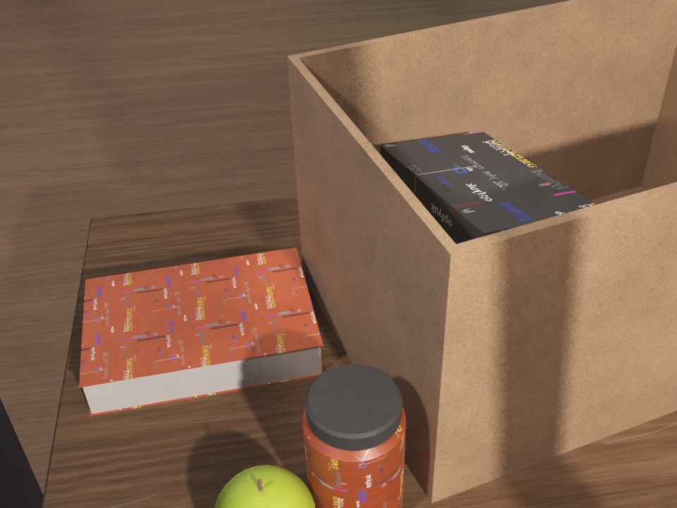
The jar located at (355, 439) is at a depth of 46 cm.
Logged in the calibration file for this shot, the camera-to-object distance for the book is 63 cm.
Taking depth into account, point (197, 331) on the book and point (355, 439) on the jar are 22 cm apart.
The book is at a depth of 63 cm.
